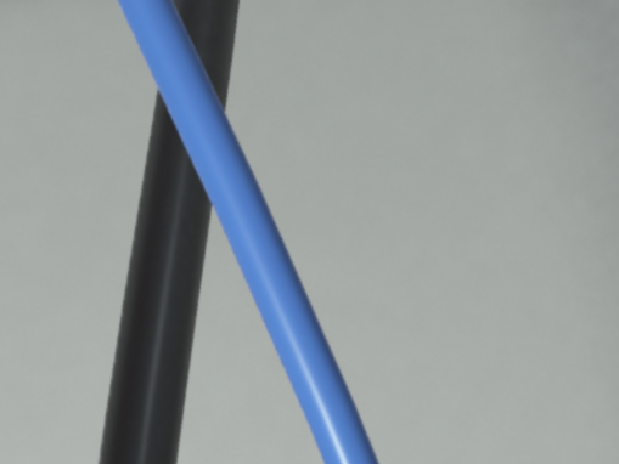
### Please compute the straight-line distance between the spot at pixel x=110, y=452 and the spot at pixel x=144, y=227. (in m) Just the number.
0.044

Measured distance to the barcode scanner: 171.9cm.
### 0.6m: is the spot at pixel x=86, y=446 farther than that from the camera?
Yes

